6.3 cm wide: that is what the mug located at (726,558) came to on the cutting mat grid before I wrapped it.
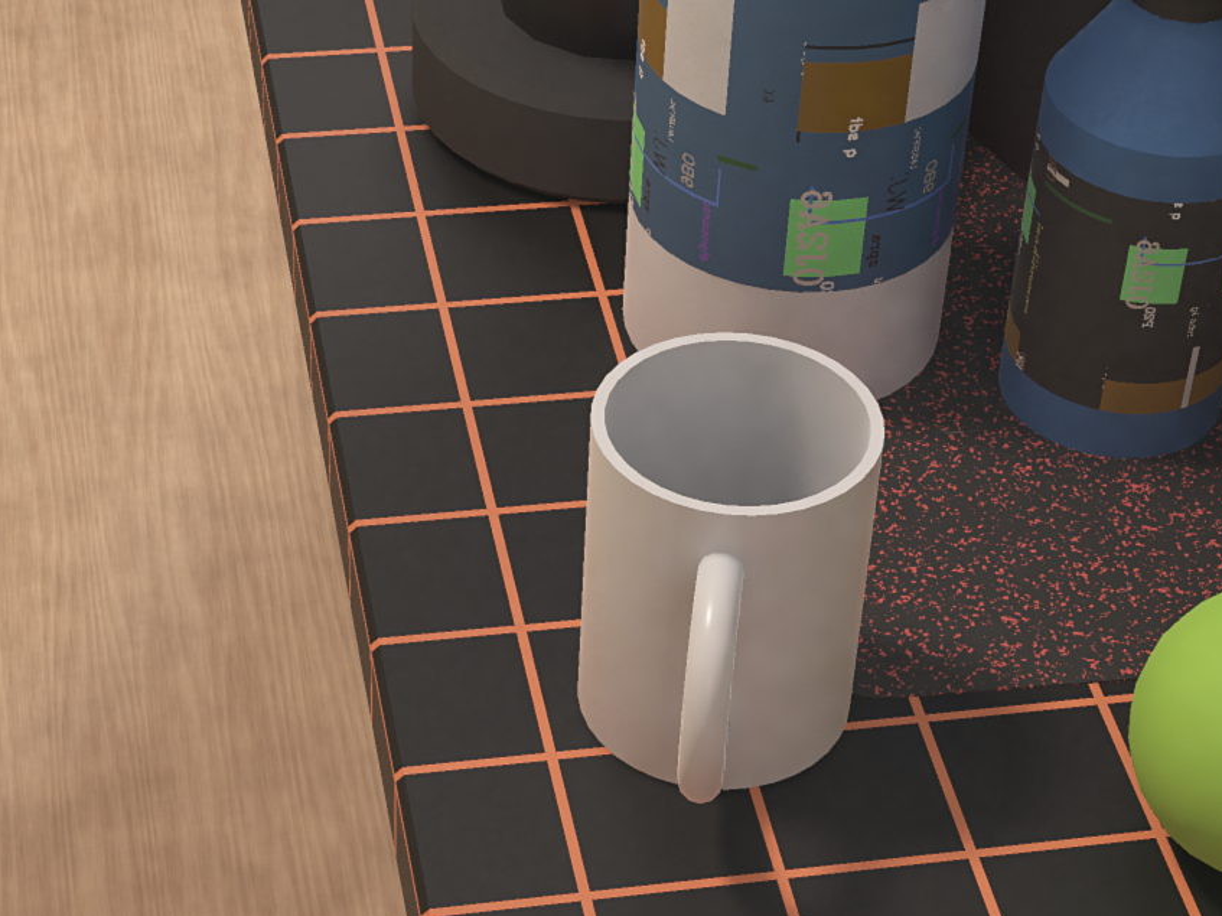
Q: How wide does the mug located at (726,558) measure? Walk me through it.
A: Physical size = 6.3 cm (as stated)
No estimate is needed, so the answer is 6.3 cm.
